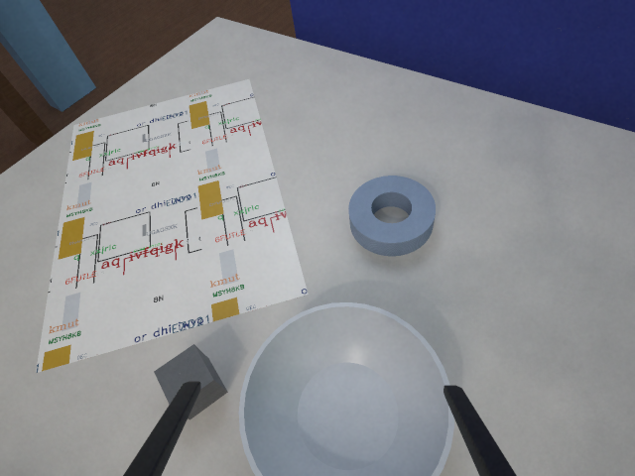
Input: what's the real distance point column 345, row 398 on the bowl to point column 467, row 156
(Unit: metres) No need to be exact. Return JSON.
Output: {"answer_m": 0.24}
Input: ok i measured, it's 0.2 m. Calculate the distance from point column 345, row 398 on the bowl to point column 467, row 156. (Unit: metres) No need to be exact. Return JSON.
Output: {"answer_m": 0.2}
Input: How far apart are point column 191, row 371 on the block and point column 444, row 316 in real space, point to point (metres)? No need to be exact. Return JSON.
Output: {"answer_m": 0.15}
